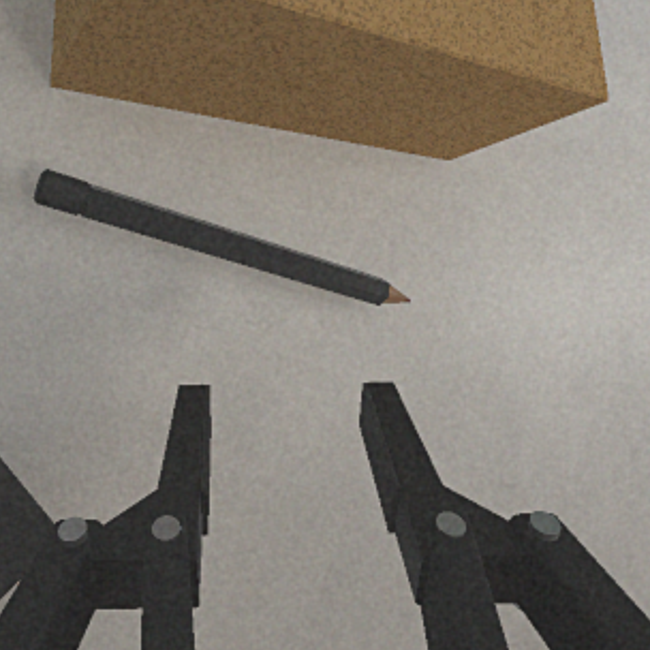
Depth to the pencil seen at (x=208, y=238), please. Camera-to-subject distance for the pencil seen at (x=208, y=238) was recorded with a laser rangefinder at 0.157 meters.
0.157 meters.
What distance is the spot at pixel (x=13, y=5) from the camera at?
About 0.137 meters.
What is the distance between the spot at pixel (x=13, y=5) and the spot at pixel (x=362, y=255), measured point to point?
About 0.122 meters.
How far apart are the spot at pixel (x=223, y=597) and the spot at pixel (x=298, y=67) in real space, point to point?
About 0.13 meters.
